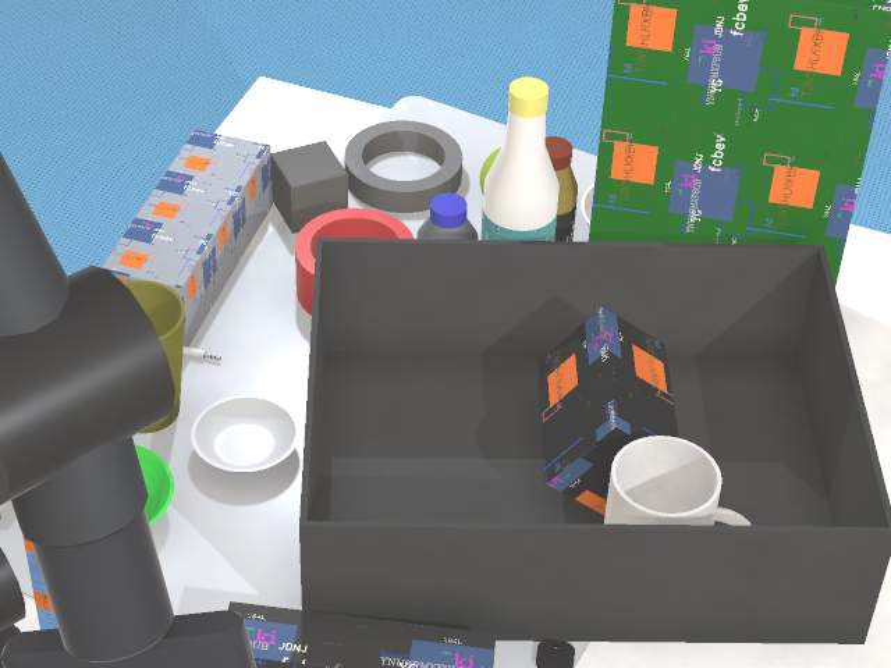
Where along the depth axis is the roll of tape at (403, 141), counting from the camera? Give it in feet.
5.6 feet
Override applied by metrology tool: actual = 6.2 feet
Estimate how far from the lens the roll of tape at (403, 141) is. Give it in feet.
6.2 feet
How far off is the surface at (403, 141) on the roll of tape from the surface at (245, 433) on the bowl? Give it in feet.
1.4 feet
